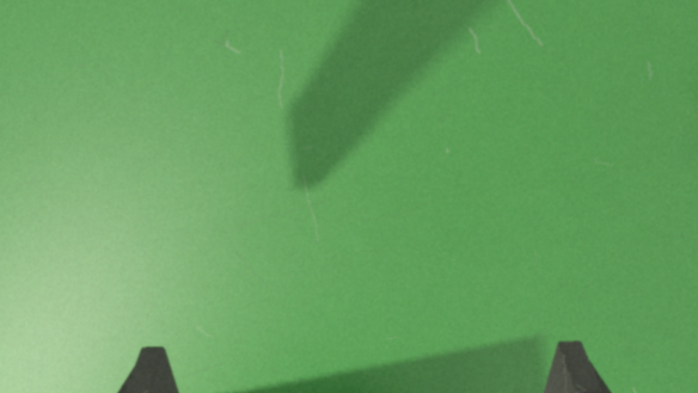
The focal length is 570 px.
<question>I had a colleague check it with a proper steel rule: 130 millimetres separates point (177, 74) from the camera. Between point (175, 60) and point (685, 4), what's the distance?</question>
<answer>Straight line: 111 millimetres.</answer>
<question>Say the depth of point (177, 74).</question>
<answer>130 millimetres.</answer>
